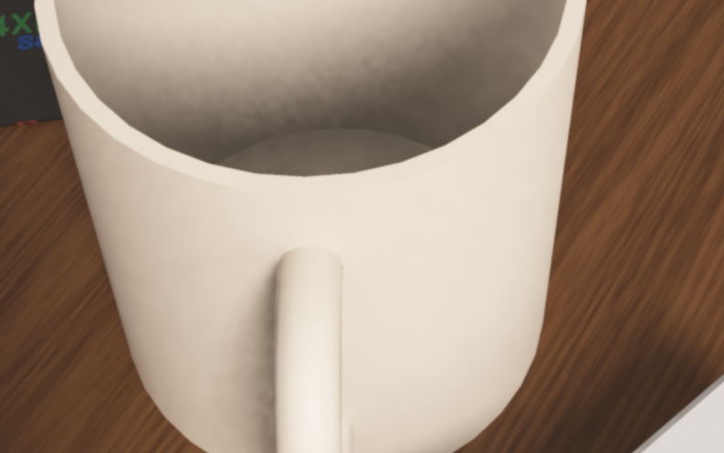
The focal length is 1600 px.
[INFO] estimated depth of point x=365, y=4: 32.1 cm
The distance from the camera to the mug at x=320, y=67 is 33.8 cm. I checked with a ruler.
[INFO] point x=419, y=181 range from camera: 23.3 cm
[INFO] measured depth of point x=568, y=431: 31.7 cm
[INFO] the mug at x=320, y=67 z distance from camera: 33.8 cm
